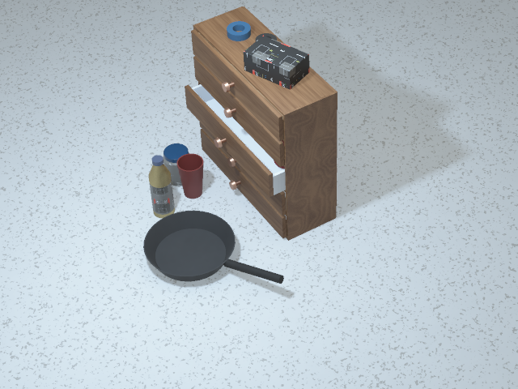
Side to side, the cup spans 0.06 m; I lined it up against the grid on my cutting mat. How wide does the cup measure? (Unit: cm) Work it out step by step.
True size = 6.0 cm (given)
Answer: 6.0 cm
